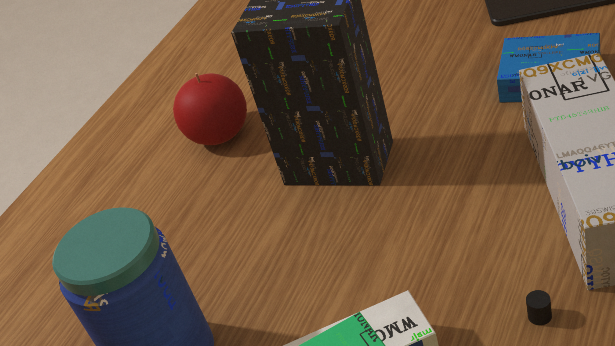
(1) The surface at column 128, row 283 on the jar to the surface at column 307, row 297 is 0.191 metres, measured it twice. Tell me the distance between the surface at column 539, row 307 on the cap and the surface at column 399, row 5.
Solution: The straight-line distance between the surface at column 539, row 307 on the cap and the surface at column 399, row 5 is 0.565 metres.
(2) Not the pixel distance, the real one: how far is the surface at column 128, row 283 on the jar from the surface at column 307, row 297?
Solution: From the surface at column 128, row 283 on the jar to the surface at column 307, row 297 it is 0.191 metres.
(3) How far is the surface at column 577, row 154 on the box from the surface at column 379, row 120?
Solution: The vector from the surface at column 577, row 154 on the box to the surface at column 379, row 120 has a length of 0.215 metres.
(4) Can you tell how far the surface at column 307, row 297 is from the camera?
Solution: The surface at column 307, row 297 sits 0.769 metres from the camera.
